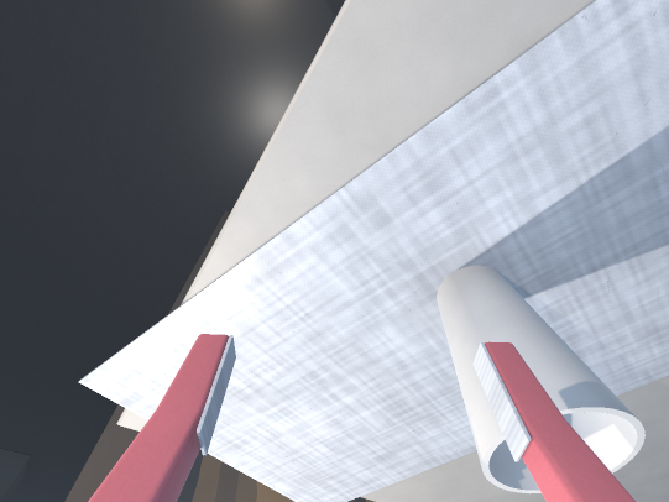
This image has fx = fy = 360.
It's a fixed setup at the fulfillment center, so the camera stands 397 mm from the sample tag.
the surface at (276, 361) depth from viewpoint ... 279 mm
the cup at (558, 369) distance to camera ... 153 mm
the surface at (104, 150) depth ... 1035 mm
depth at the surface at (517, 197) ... 210 mm
